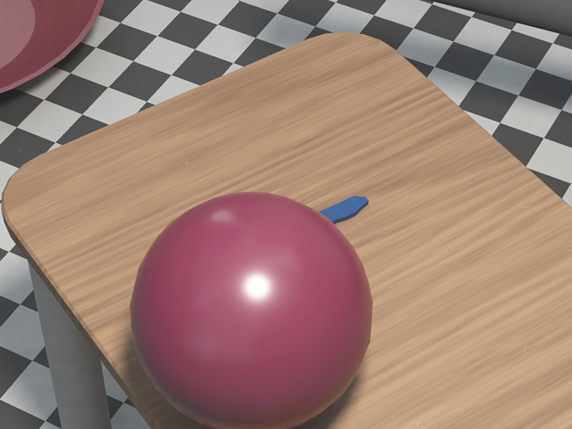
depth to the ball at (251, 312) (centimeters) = 37.6
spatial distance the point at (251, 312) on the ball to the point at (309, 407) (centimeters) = 3.4
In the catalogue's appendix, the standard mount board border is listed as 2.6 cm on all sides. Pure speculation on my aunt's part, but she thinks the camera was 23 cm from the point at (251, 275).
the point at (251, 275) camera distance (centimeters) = 37.8
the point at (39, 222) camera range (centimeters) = 48
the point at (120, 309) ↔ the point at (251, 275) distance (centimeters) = 8.8
